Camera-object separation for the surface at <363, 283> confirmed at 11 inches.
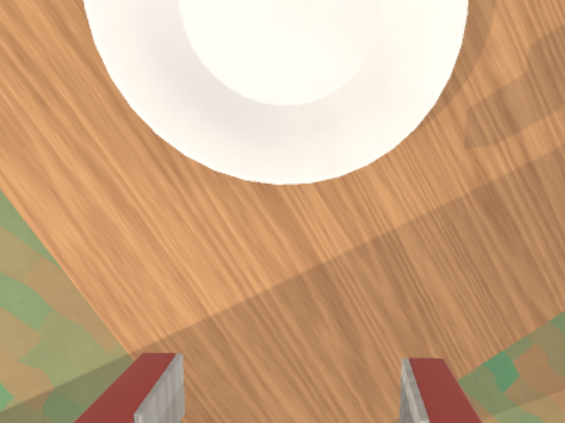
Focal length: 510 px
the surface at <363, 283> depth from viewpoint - 11 inches.
